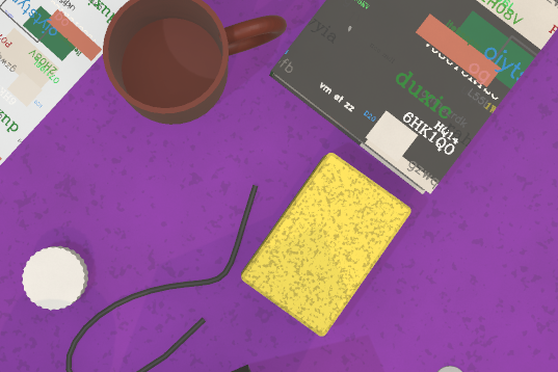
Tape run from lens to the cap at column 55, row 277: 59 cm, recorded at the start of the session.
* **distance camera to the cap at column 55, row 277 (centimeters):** 59
